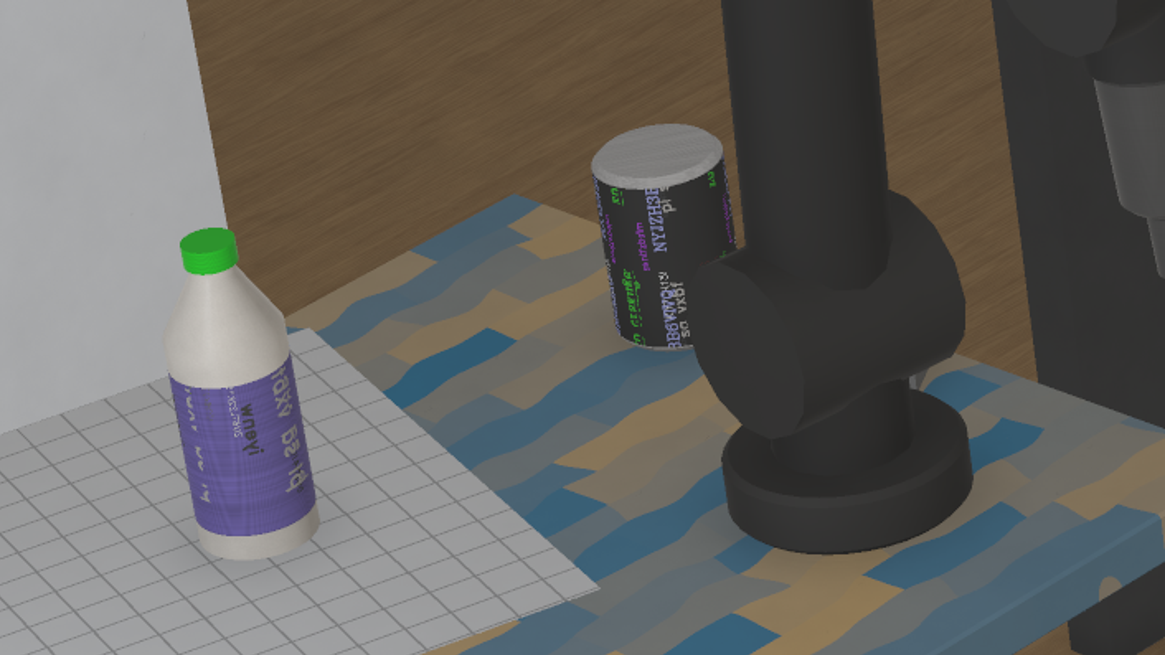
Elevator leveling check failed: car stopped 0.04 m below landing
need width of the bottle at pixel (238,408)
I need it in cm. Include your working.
Depth ≈ 402.2 cm
Opposite edges: (175, 404), (294, 382)
Apparent span = √((294 − 175)² + (404 − 382)²) = 121 px
Focal length ≈ 7450 px
Physical span = depth × apparent span / focal length = 402.2 × 121 / 7450 = 6.5 cm
